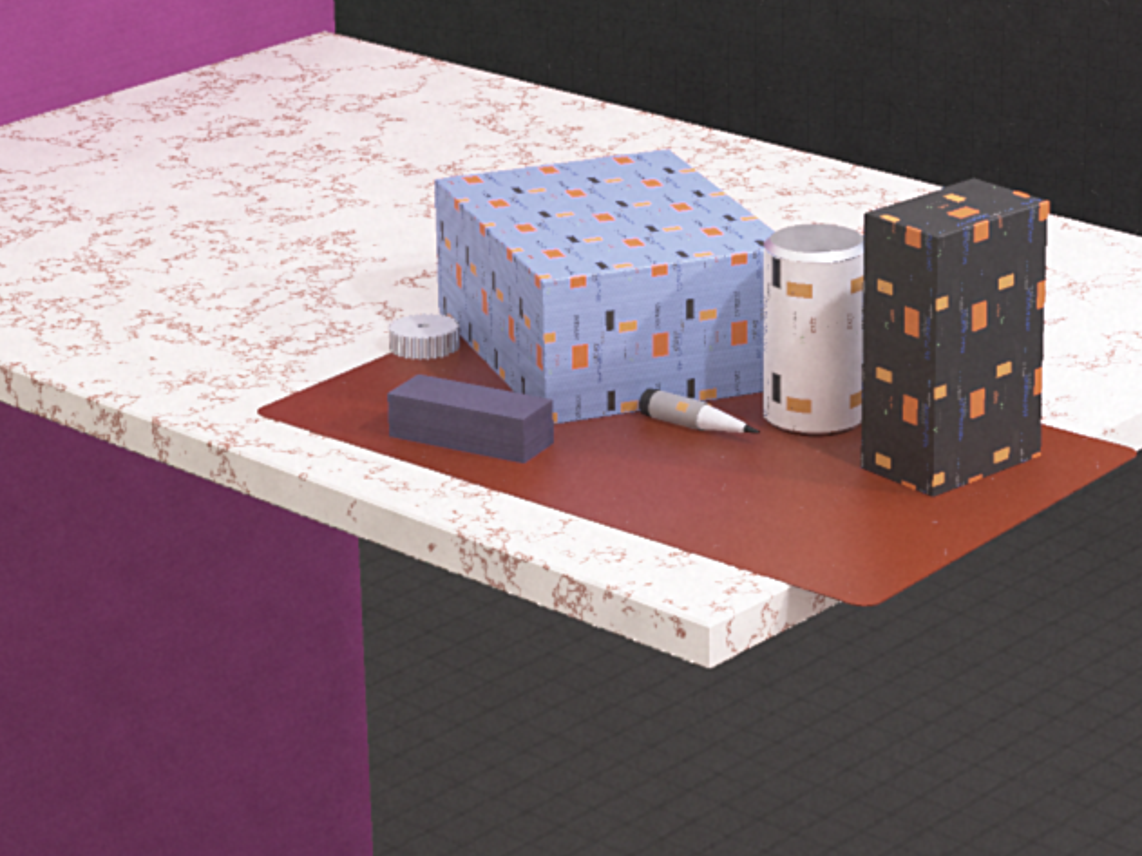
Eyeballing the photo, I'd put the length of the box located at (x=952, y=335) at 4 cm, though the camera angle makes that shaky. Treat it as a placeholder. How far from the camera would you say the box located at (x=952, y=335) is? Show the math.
Actual size ≈ 18.4 cm
Edge pixels: (951, 489), (956, 185)
Apparent size = √((956 - 951)² + (489 - 185)²) = 304 px
Focal length ≈ 3580 px
Depth = focal length · actual size / apparent size = 3580 · 18.4 / 304 = 216.7 cm
